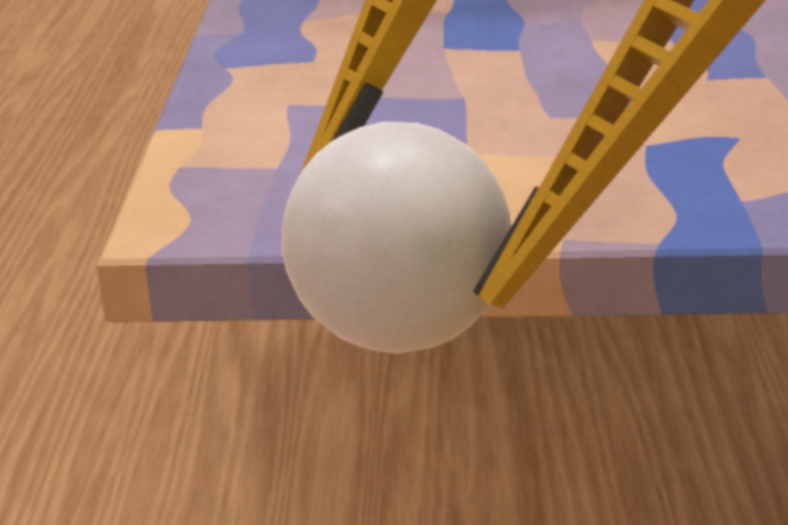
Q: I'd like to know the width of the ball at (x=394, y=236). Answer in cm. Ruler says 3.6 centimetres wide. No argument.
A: 3.6 centimetres.
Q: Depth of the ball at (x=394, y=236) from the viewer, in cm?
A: 22.2 centimetres.
